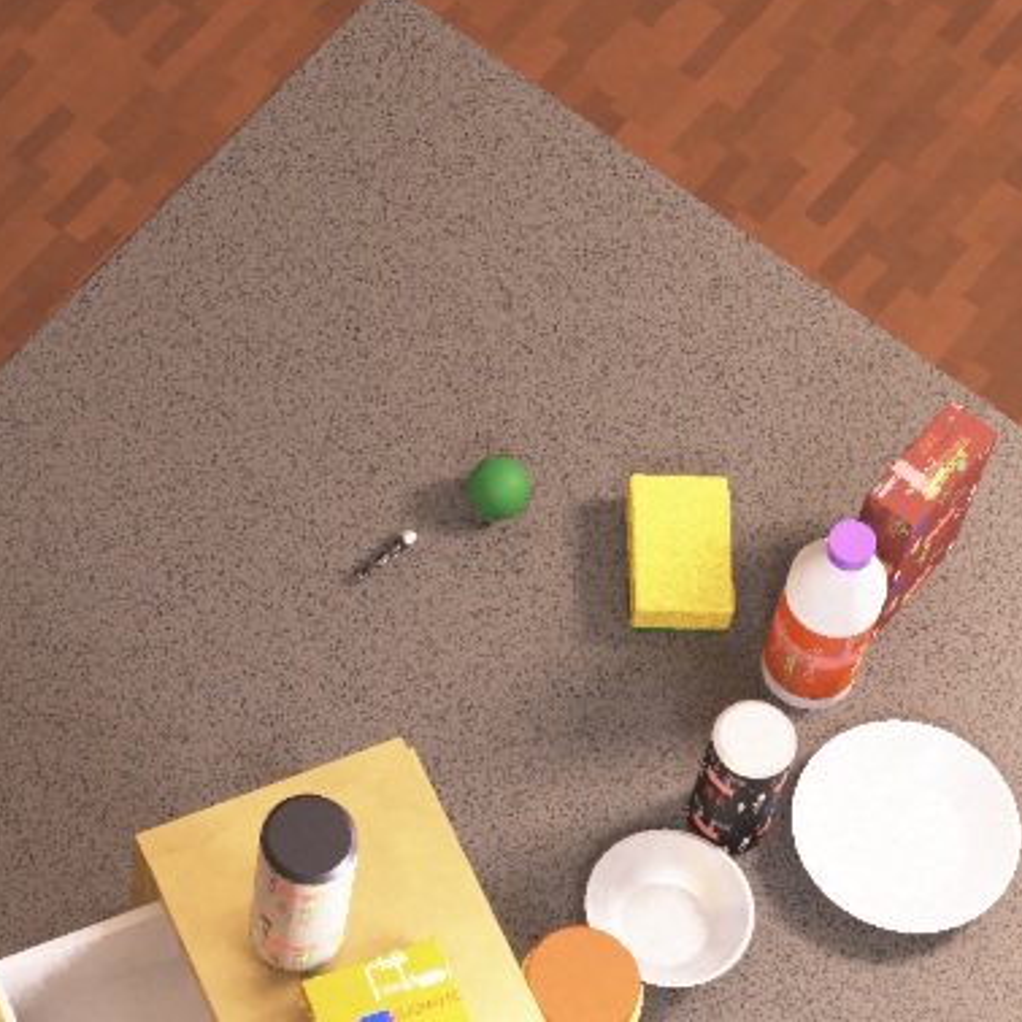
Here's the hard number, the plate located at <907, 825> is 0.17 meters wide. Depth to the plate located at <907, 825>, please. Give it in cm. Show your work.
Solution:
True span ≈ 17.0 cm (given)
Endpoints: (793, 827), (1017, 827)
Span in the image = 1017 − 793 = 224 px
Focal length ≈ 4650 px
Depth = focal length × true span / span in the image = 4650 × 17.0 / 224 = 352.9 cm
